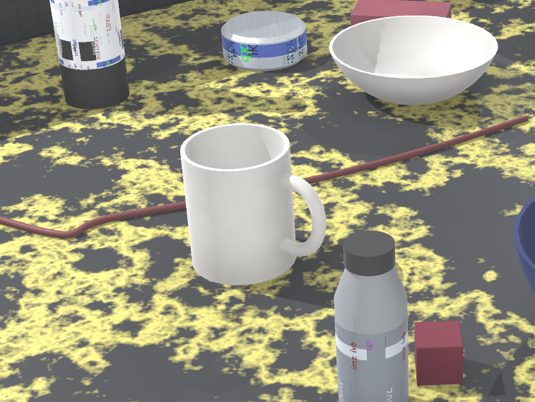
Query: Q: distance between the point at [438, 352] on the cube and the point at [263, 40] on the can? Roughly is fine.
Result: ~54 centimetres
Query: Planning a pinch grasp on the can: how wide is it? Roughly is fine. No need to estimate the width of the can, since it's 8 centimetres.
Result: 8 centimetres
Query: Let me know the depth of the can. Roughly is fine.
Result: ~119 centimetres
